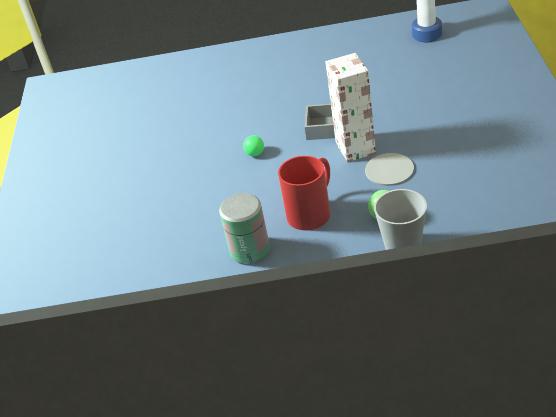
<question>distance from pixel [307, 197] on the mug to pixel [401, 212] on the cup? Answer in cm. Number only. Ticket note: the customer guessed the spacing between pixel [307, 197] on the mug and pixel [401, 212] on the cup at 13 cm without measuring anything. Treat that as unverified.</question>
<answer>16.7</answer>
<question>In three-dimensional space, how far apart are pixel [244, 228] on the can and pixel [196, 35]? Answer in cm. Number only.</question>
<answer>254.9</answer>
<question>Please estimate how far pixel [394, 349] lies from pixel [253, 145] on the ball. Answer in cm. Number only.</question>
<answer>70.3</answer>
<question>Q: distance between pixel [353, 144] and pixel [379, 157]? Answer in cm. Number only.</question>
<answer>6</answer>
